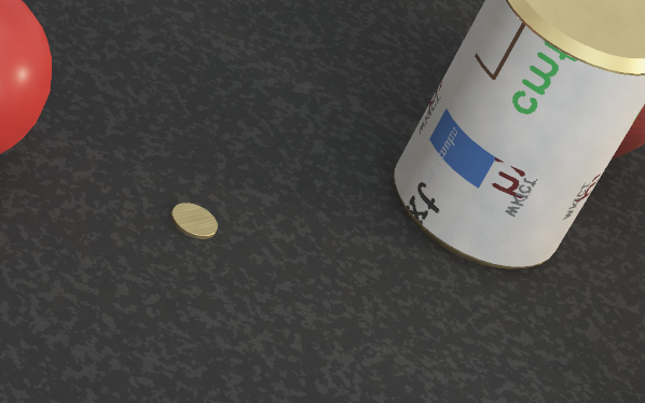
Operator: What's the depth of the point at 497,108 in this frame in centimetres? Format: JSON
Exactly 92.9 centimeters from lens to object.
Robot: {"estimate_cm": 92.9}
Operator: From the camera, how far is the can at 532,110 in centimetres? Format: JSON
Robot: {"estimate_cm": 92.3}
